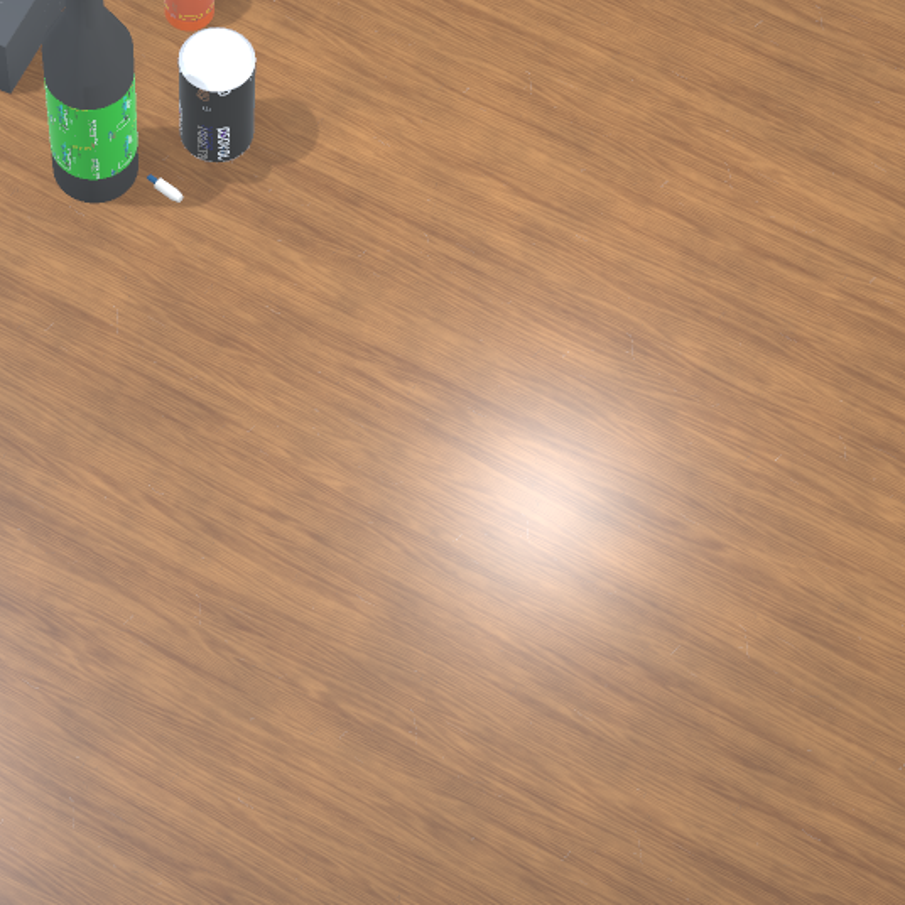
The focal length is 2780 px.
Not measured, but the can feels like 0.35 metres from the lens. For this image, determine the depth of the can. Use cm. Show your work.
Physical size ≈ 6.4 cm
Edges: (179, 94), (254, 94)
Size in pixels = 254 - 179 = 75 px
Depth = focal length * physical size / size in pixels = 2780 * 6.4 / 75 = 237.2 cm
